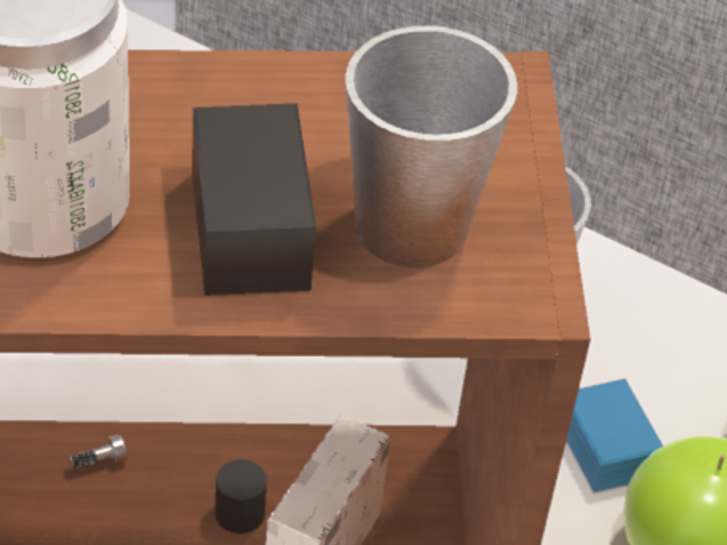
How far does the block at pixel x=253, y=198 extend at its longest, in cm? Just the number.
8.1
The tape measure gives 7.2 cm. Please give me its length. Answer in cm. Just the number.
7.2
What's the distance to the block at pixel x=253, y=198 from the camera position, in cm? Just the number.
76.2
